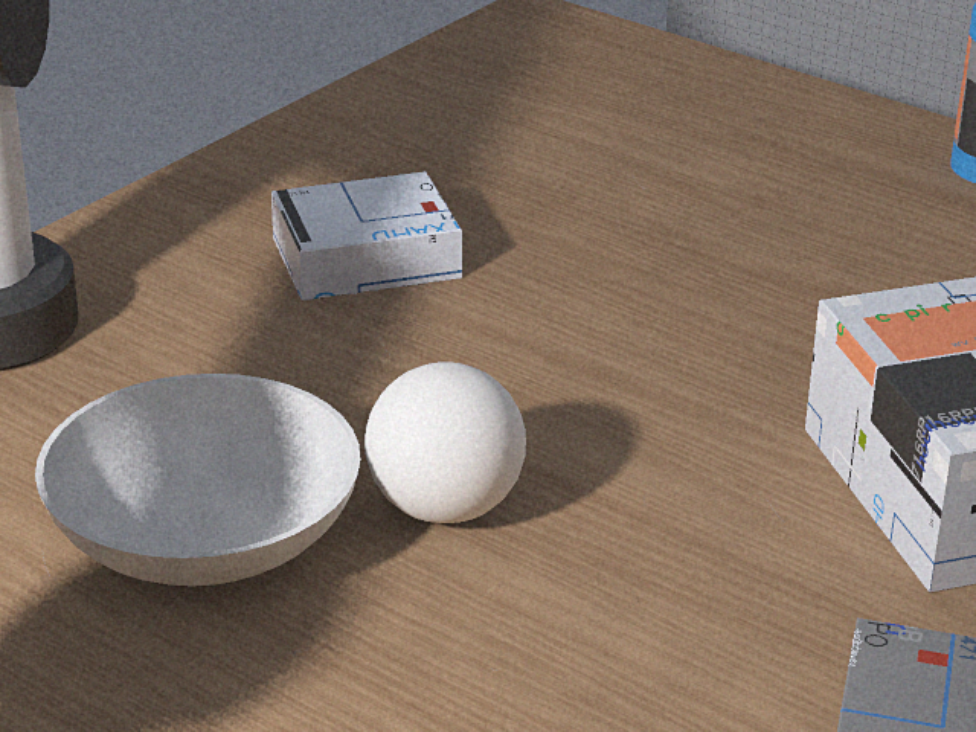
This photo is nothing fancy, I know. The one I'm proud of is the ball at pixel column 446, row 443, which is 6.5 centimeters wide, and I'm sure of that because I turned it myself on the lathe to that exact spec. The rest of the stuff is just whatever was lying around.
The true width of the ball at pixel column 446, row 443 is 6.5 centimeters.
